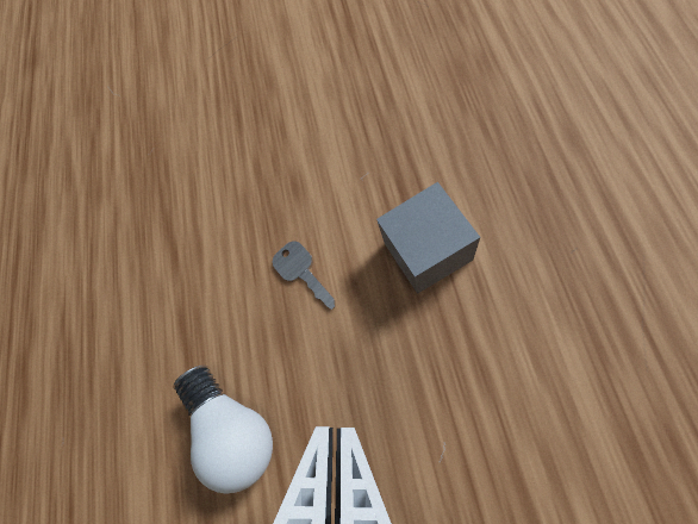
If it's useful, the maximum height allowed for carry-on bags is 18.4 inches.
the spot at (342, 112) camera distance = 8.8 inches
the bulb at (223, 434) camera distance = 6 inches
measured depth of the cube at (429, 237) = 6.3 inches
